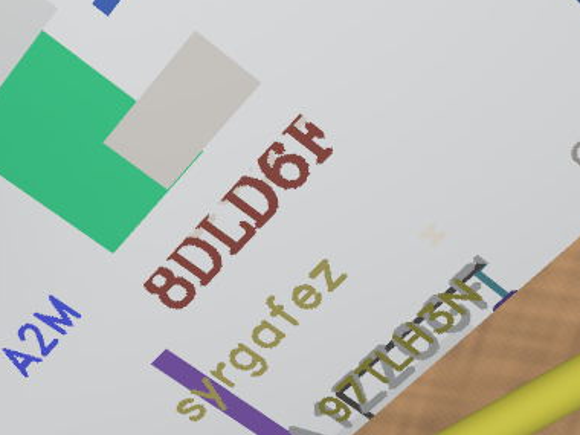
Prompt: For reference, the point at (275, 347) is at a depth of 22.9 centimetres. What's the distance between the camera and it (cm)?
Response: 22.9

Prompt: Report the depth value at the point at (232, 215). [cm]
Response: 21

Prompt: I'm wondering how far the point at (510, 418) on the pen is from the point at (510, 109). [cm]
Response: 8.4

